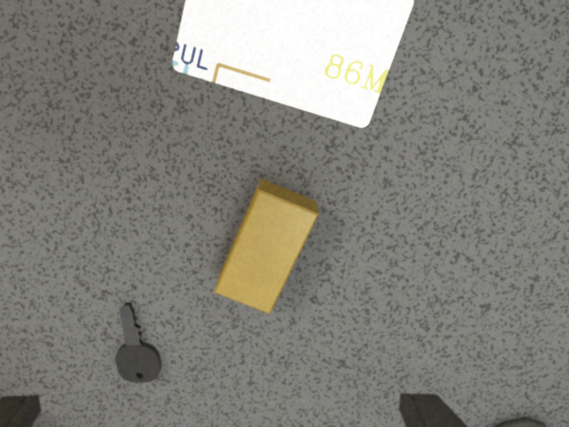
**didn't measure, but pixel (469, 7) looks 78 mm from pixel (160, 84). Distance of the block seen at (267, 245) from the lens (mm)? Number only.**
213

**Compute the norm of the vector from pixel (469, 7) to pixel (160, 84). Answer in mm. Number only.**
128

